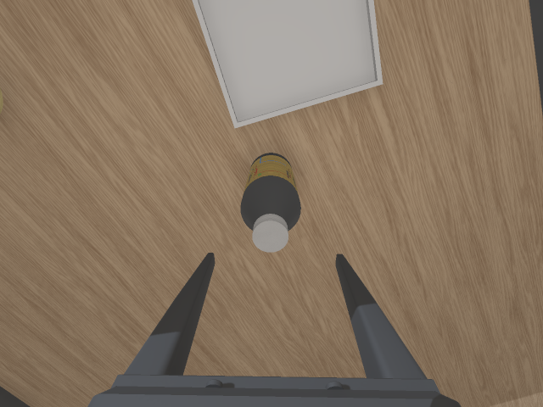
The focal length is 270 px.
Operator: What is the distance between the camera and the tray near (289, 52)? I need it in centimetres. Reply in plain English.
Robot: The depth of the tray near (289, 52) is 32 cm.
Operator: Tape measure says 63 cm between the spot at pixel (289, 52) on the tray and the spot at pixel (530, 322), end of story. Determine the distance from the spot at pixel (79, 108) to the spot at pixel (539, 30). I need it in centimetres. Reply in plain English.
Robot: Between the spot at pixel (79, 108) and the spot at pixel (539, 30), the distance is 167 cm.
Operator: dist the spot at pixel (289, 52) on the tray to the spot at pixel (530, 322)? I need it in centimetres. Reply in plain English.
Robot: Going straight from the spot at pixel (289, 52) on the tray to the spot at pixel (530, 322) covers 63 cm.
